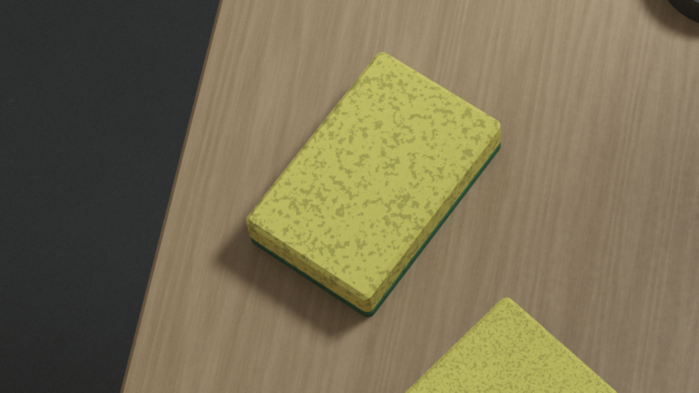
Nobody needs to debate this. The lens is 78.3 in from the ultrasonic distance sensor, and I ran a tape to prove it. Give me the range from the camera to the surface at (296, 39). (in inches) About 42.6 in.
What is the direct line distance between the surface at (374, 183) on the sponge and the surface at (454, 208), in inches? About 1.7 in.
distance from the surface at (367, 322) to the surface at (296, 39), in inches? About 6.1 in.
